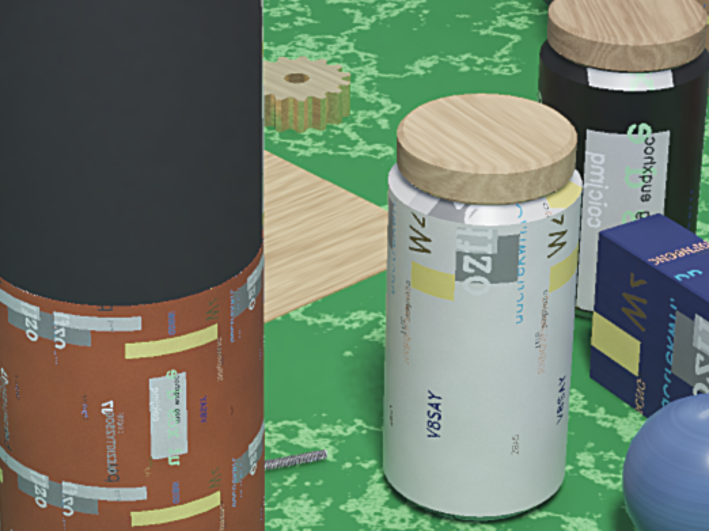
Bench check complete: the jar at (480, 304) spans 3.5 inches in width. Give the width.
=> 3.5 inches
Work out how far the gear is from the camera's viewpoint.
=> approximately 64.1 inches
